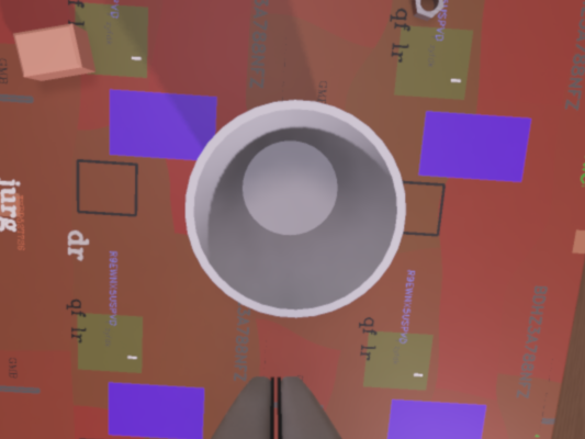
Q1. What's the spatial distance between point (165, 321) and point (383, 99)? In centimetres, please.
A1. The segment joining point (165, 321) and point (383, 99) has a length of 16.7 centimetres.

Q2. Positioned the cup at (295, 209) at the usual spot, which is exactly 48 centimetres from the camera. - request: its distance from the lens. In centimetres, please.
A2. Along the camera's viewing axis, the cup at (295, 209) is 48 centimetres out.

